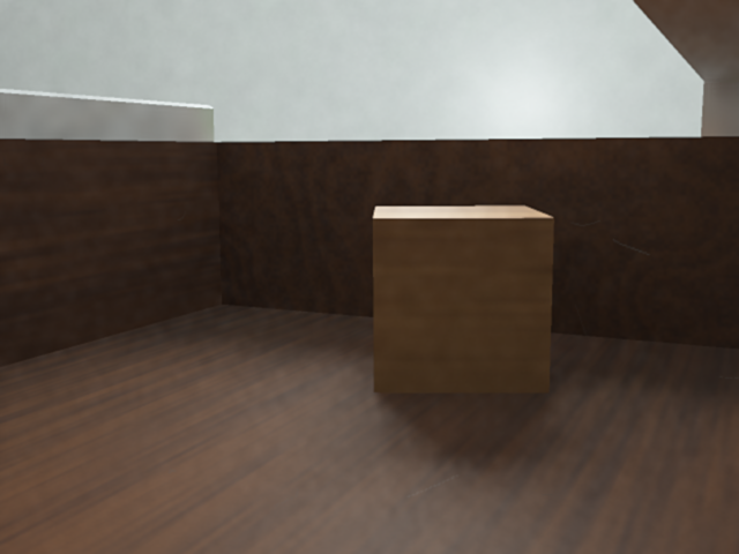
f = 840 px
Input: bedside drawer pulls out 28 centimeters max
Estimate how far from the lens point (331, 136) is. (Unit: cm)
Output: 272.8
